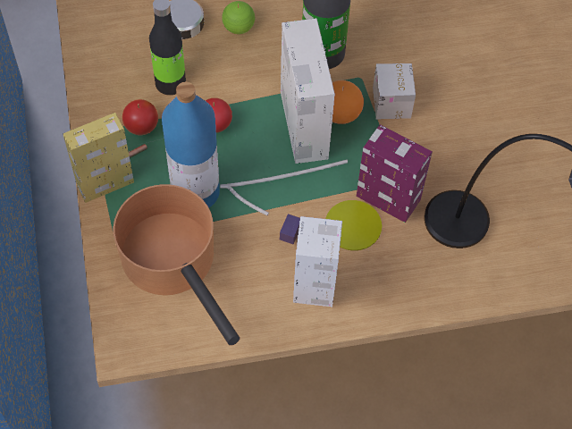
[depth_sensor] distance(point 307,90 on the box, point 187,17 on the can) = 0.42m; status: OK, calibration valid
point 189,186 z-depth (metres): 1.96
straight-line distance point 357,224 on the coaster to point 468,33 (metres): 0.51
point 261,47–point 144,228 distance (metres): 0.47
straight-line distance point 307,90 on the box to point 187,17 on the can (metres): 0.42
